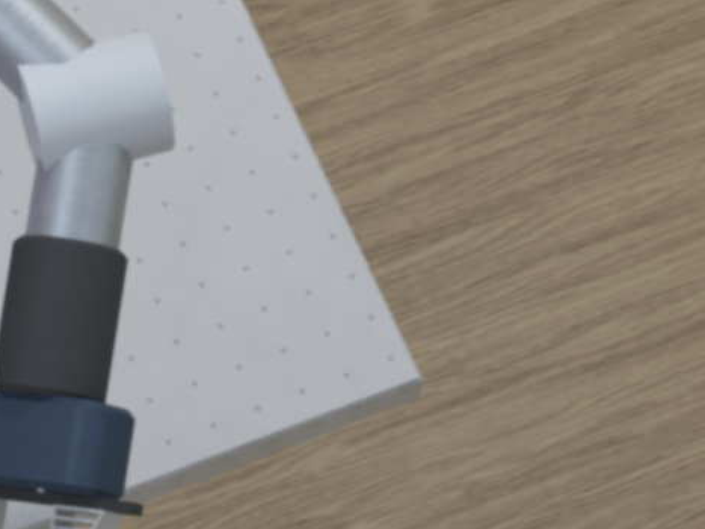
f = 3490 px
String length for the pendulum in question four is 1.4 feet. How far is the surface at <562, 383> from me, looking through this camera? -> 9.7 feet
